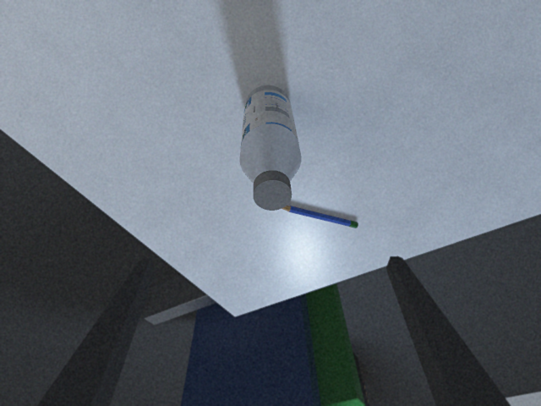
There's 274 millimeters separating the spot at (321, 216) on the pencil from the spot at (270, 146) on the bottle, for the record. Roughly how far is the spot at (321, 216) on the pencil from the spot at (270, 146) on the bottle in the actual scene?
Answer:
274 millimeters
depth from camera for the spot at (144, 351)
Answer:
roughly 2871 millimeters
